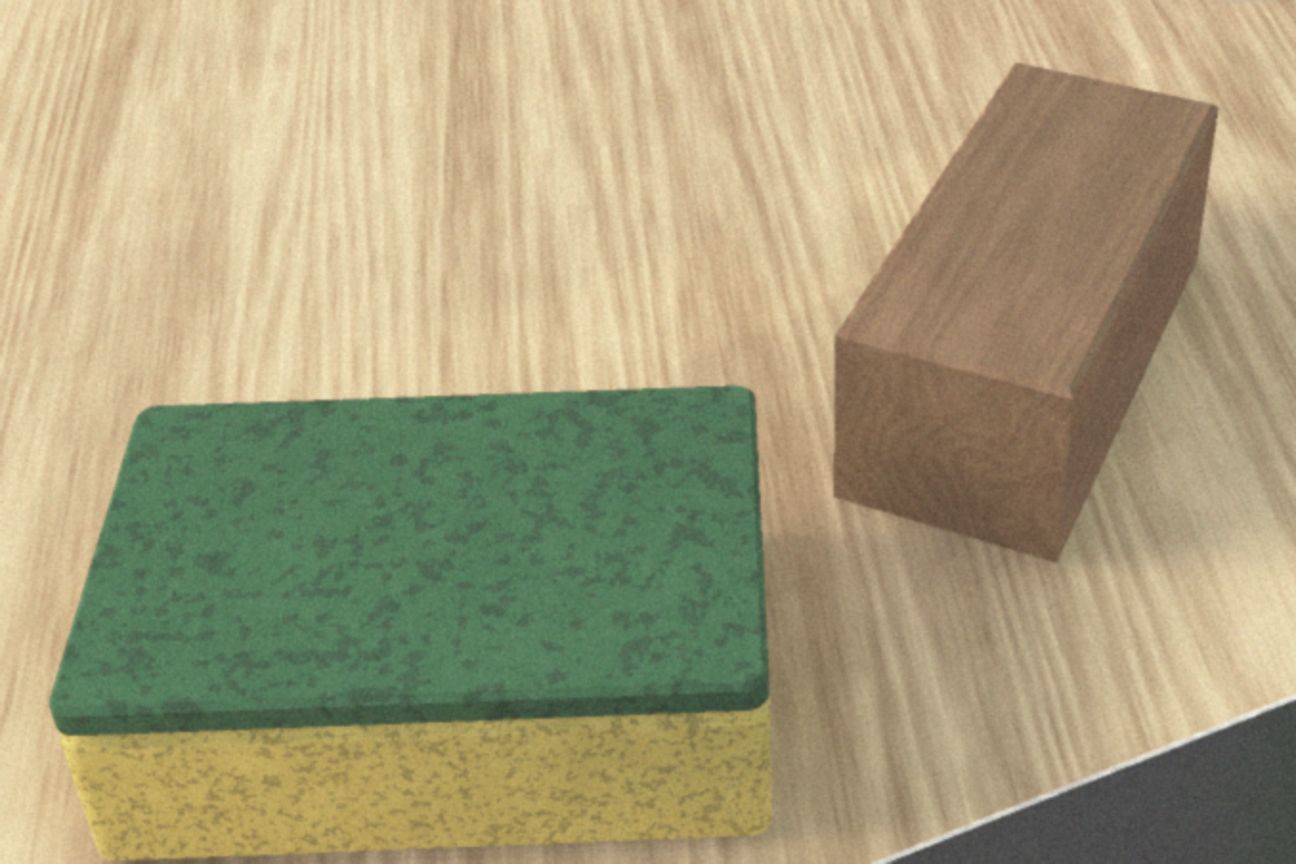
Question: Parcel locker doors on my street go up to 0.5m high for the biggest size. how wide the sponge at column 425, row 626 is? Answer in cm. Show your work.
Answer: Depth ≈ 29.4 cm
Opposite edges: (68, 635), (766, 608)
Size in the image = √((766 - 68)² + (635 - 608)²) = 699 px
Focal length ≈ 2080 px
True size = depth · size in the image / focal length = 29.4 · 699 / 2080 = 9.9 cm
